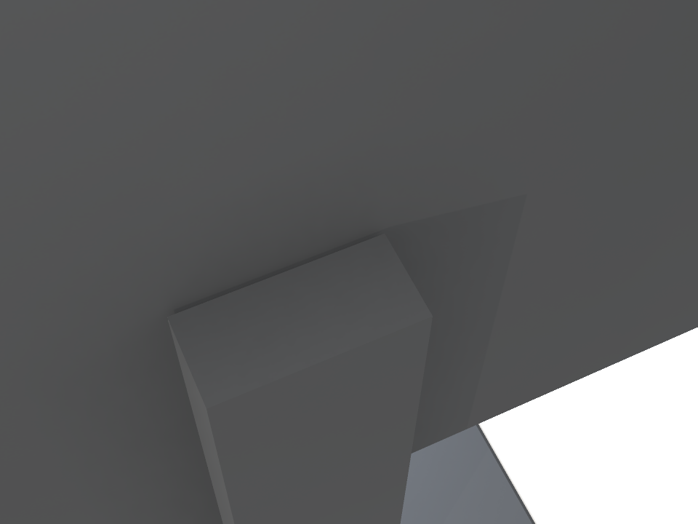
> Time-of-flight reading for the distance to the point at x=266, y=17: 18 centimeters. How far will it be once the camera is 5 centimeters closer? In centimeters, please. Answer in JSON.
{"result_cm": 13}
